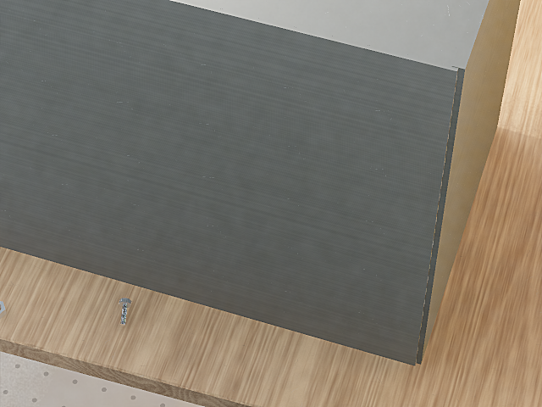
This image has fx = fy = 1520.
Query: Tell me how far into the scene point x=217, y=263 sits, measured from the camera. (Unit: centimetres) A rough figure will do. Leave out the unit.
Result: 143
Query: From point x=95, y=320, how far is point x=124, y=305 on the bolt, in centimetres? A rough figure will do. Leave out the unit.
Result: 3
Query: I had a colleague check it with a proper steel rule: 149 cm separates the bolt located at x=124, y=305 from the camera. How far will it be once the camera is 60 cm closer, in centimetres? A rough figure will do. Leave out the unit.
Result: 89
